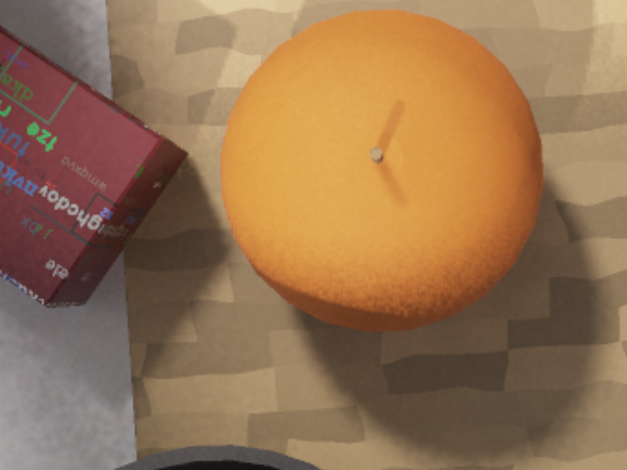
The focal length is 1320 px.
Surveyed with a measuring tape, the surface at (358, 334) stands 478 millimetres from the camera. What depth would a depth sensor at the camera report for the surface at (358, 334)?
478 millimetres
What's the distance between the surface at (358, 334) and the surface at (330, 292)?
about 81 millimetres
